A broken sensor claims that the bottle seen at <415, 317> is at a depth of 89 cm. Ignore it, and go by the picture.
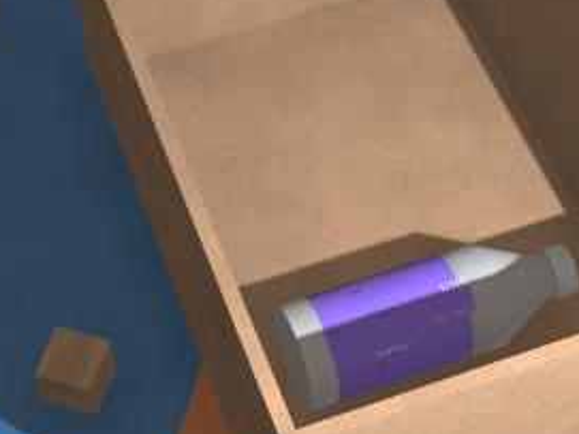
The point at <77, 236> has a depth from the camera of 89 cm.
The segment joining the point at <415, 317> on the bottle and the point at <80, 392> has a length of 19 cm.
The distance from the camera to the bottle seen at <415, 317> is 78.6 cm.
